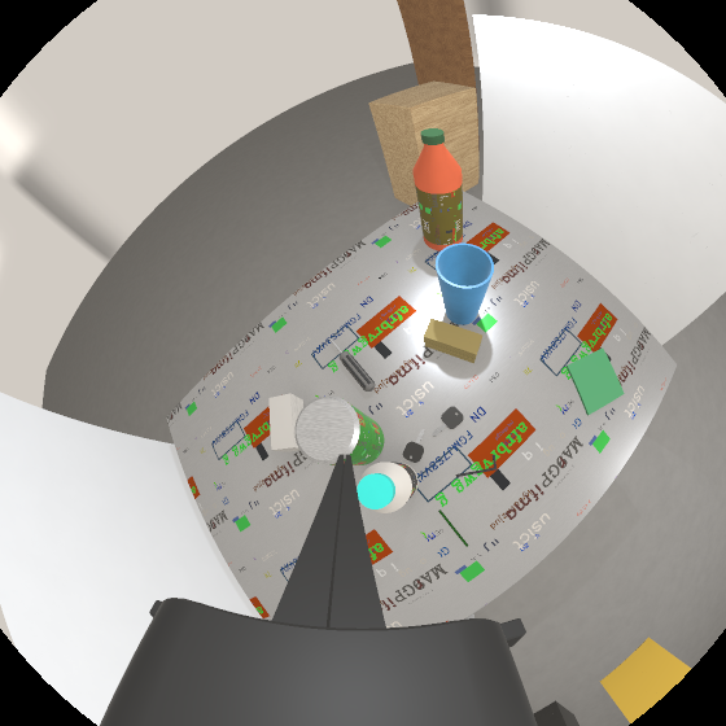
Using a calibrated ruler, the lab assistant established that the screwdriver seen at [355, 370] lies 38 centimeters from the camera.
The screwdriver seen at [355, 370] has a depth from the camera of 38 centimeters.
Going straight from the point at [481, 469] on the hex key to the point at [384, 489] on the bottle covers 16 centimeters.
